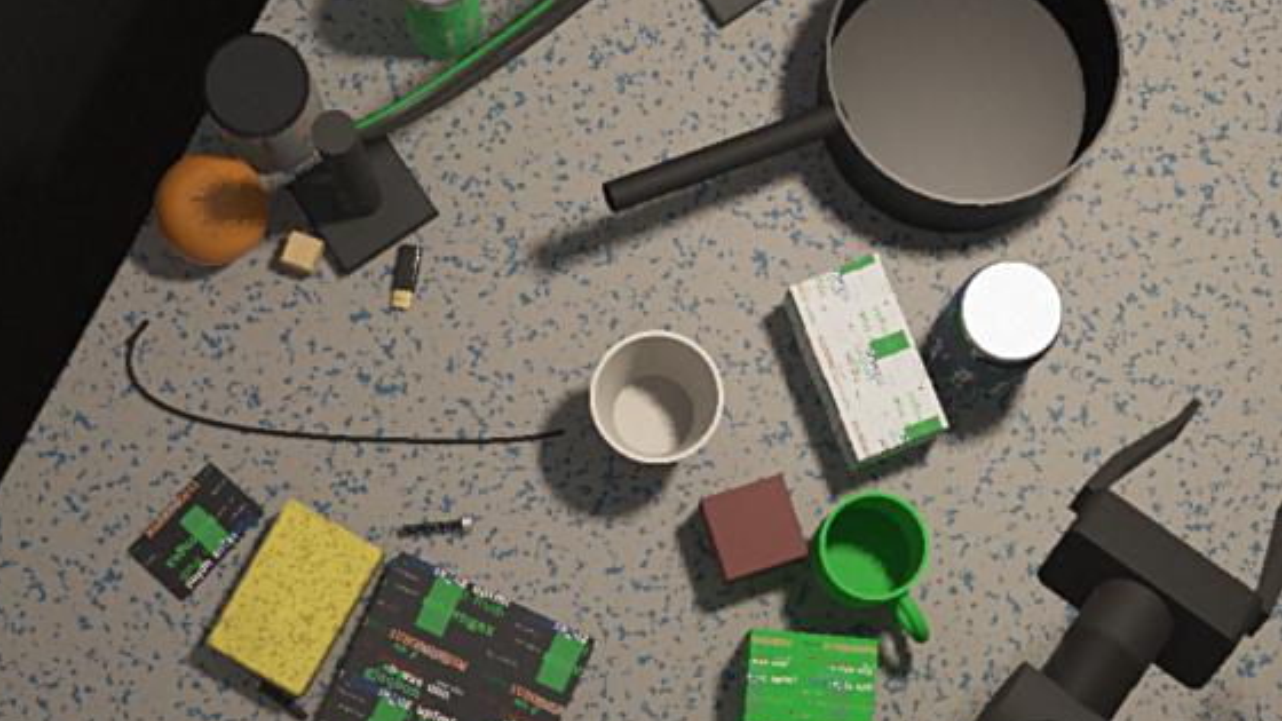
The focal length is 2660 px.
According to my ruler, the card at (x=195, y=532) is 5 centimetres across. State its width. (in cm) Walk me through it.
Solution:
Actual size ≈ 5.0 cm (given)
There's nothing to calculate: the width is 5.0 cm.
